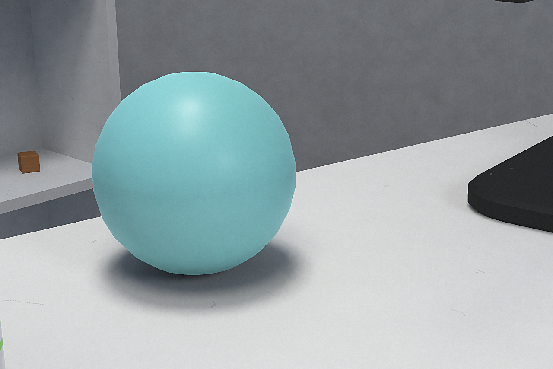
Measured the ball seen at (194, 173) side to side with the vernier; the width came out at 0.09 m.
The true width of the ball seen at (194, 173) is 0.09 m.
